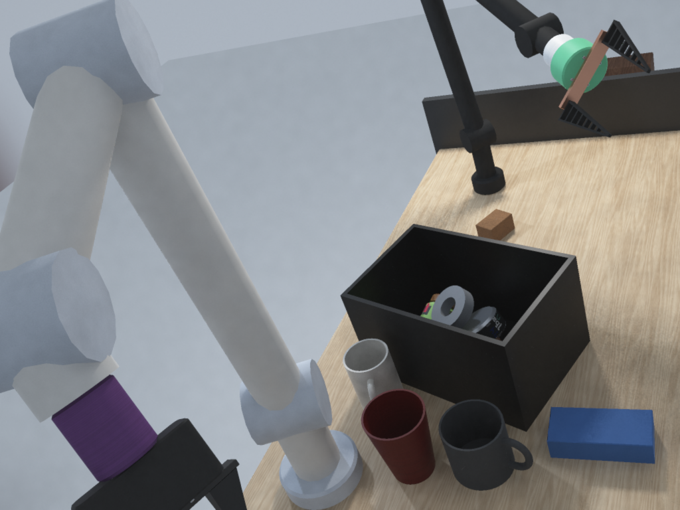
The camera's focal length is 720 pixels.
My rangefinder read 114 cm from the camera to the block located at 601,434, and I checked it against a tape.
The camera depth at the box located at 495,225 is 168.7 cm.
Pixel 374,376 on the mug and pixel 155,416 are 233 cm apart.
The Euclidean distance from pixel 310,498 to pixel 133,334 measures 298 cm.
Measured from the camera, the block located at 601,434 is 114 cm away.
